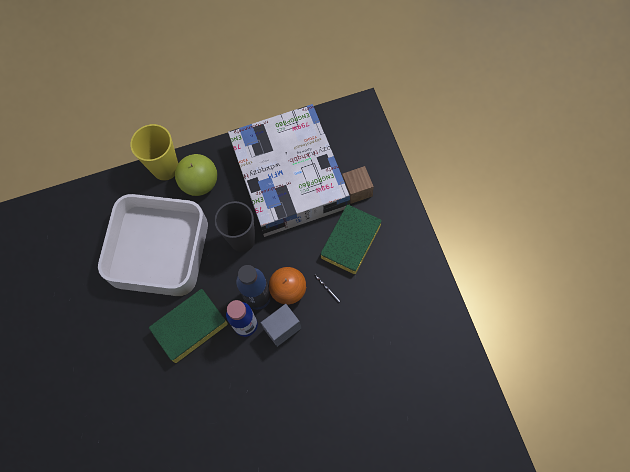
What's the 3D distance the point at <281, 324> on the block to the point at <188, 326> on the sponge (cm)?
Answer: 16.8 cm
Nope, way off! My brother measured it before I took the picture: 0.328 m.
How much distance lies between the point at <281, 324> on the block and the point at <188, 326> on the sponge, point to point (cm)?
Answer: 32.8 cm
